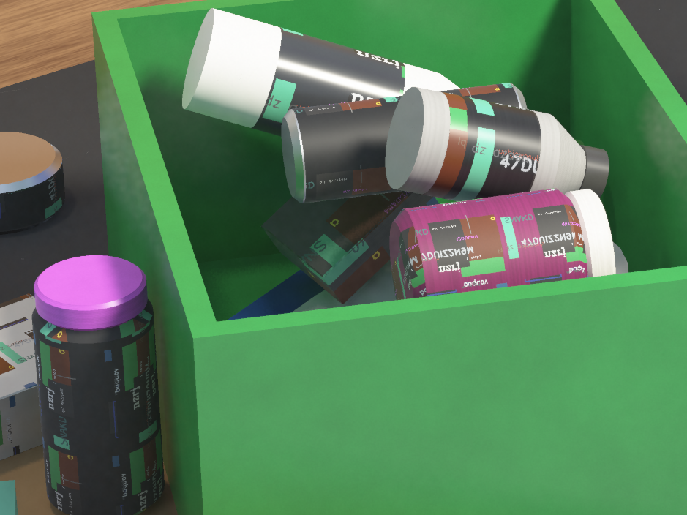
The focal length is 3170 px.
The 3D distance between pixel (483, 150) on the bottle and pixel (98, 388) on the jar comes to 0.24 metres.
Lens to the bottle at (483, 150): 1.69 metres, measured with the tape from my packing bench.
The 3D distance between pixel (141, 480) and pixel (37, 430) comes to 0.1 metres.
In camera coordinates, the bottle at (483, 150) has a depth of 1.69 metres.
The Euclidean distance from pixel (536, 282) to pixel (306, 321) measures 0.17 metres.
